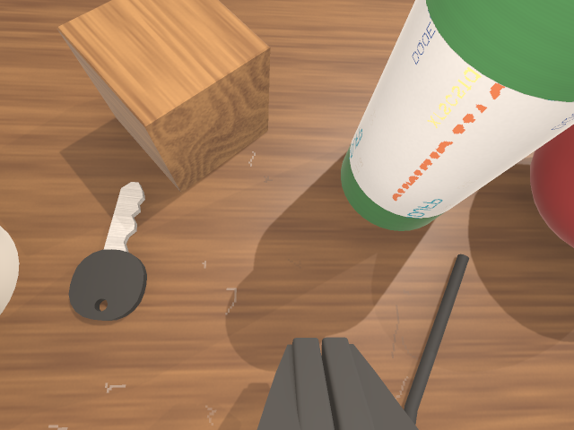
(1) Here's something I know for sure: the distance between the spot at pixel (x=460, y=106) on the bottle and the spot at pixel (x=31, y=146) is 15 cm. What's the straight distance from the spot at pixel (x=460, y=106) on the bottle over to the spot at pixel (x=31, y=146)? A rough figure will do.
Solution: The answer is 15 cm.
